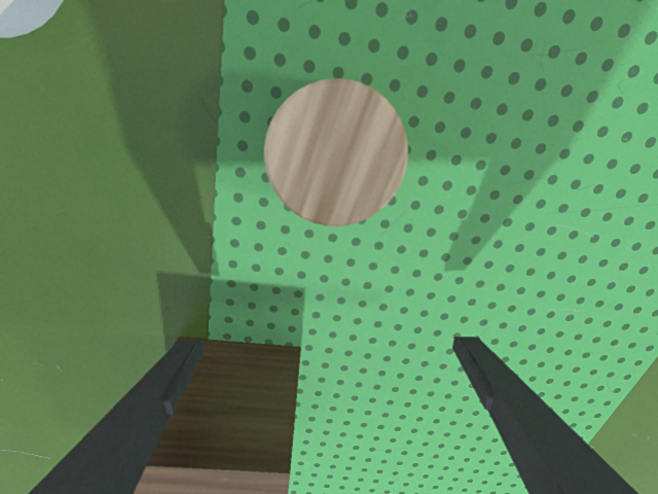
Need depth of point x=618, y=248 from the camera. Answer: Around 140 millimeters
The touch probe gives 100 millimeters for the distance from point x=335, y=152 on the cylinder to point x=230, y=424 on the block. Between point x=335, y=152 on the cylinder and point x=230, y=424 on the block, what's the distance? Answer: 100 millimeters
